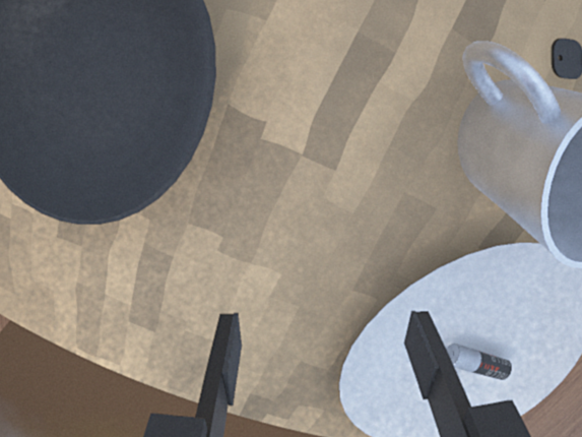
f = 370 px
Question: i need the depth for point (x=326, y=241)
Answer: approx. 22.3 cm

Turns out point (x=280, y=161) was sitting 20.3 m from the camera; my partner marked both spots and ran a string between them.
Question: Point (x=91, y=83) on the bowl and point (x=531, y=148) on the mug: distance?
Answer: approx. 22.3 cm

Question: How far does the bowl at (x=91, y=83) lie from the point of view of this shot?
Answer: approx. 18.1 cm

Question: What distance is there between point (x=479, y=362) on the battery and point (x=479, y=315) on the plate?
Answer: approx. 3.8 cm

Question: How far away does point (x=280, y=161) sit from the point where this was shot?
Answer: About 20.3 cm, going by the photo. Is 20.3 m a typo?

